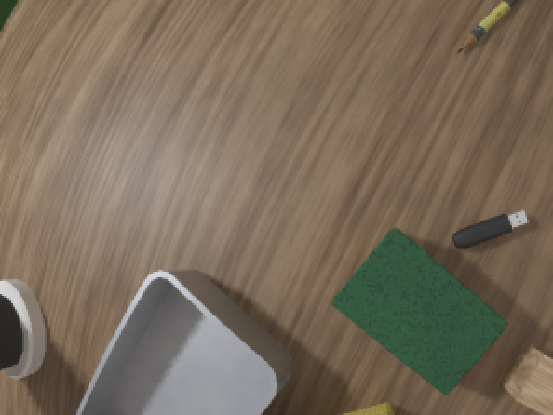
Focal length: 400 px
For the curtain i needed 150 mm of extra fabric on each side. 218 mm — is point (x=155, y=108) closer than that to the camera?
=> No
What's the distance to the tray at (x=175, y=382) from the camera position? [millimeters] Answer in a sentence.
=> The depth of the tray at (x=175, y=382) is 269 mm.
